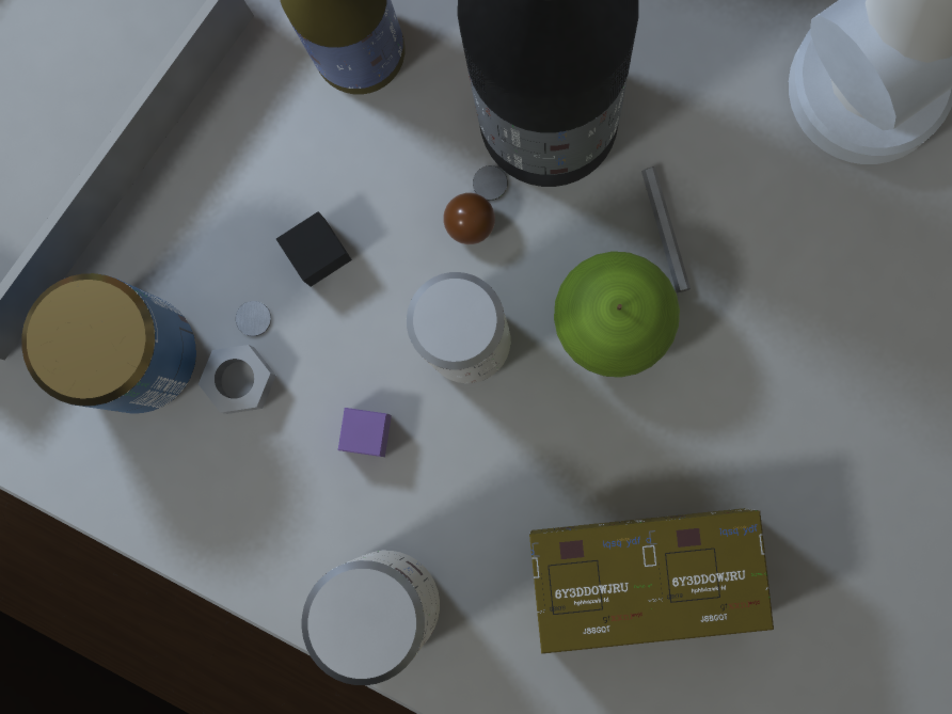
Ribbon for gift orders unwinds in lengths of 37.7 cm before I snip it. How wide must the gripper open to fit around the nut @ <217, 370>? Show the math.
Distance from the camera ≈ 94.5 cm
Edge pixels: (205, 366), (268, 392)
Size in the image = √((268 − 205)² + (392 − 366)²) = 68 px
Focal length ≈ 1550 px
Real size = distance from the camera × size in the image / focal length = 94.5 × 68 / 1550 = 4.1 cm
